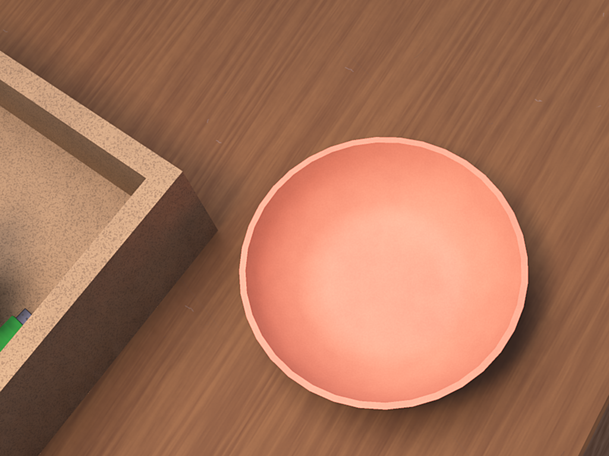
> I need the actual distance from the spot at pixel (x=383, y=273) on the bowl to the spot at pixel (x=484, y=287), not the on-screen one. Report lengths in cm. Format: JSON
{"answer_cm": 5}
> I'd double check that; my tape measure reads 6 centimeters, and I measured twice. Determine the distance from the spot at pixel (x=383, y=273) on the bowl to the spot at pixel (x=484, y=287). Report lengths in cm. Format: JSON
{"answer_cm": 6}
